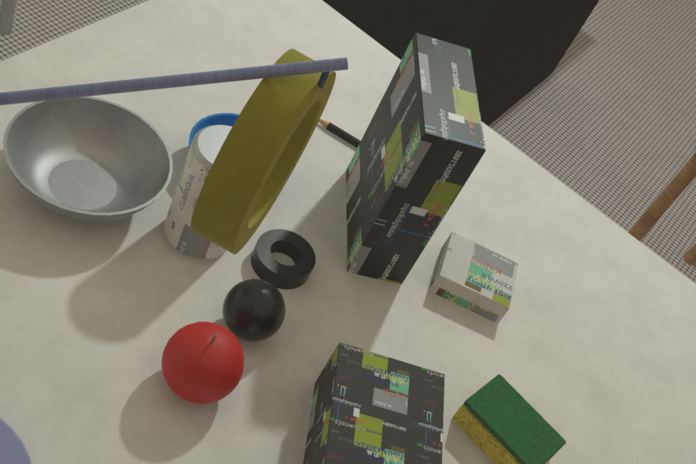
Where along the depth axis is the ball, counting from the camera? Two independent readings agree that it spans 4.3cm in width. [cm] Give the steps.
Real span ≈ 4.3 cm (from the question)
Edge pixels: (222, 310), (285, 310)
Apparent span = 285 − 222 = 63 px
Focal length ≈ 1000 px
Distance = focal length × real span / apparent span = 1000 × 4.3 / 63 = 68.3 cm
